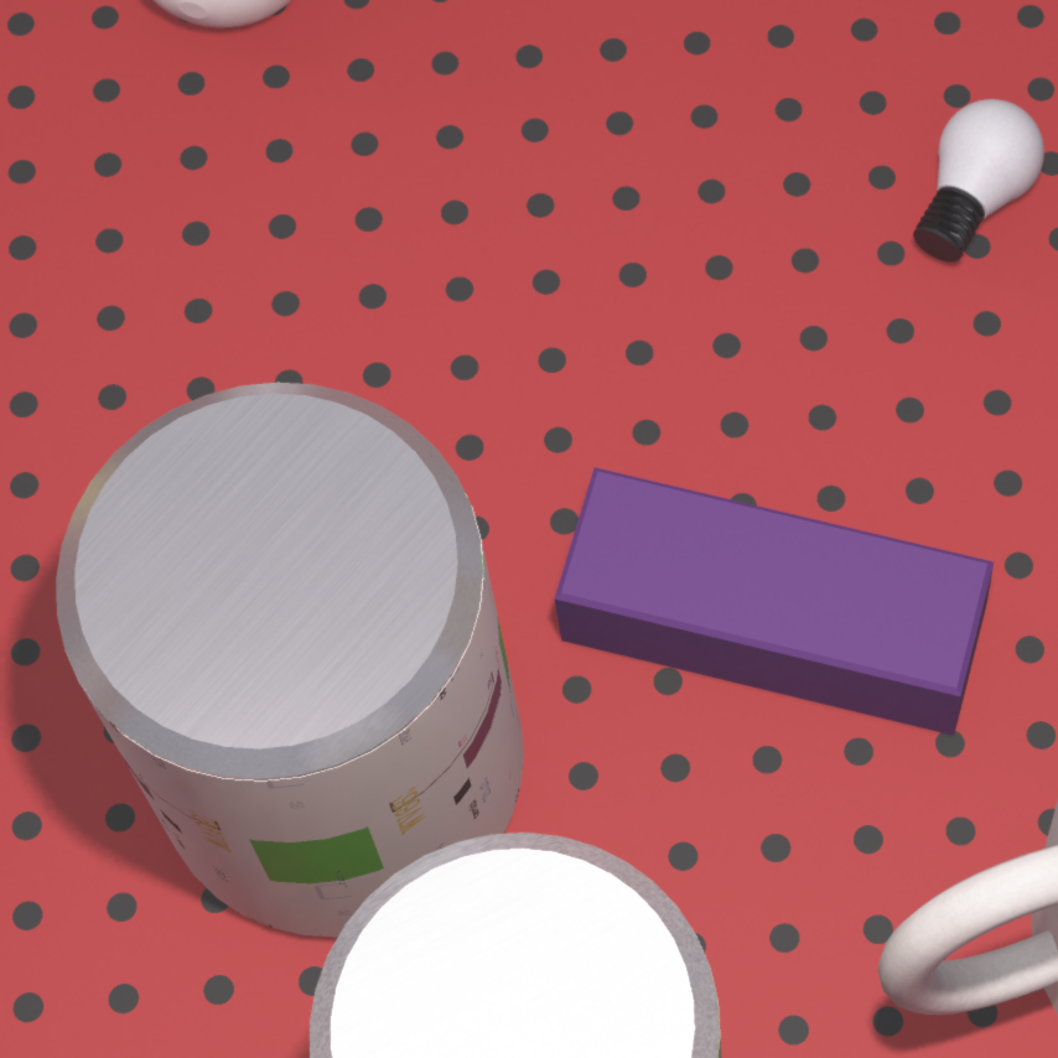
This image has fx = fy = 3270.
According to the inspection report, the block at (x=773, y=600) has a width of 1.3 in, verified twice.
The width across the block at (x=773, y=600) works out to 1.3 in.
